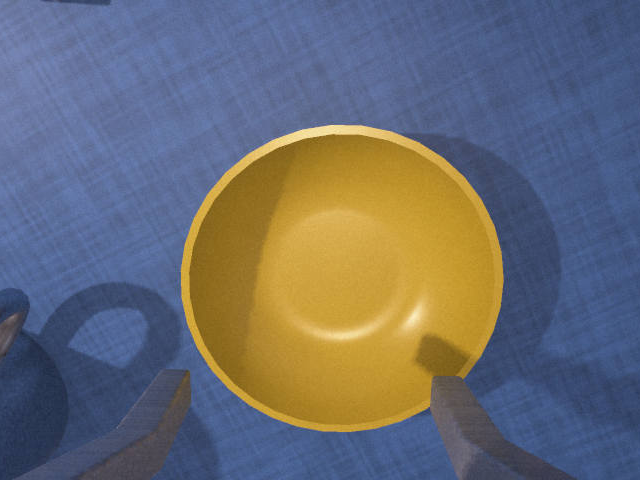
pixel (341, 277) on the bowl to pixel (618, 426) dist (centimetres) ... 13.8
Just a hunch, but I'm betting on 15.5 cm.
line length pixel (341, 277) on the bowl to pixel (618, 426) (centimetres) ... 13.8
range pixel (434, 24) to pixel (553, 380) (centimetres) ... 15.3
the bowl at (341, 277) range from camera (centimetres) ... 22.9
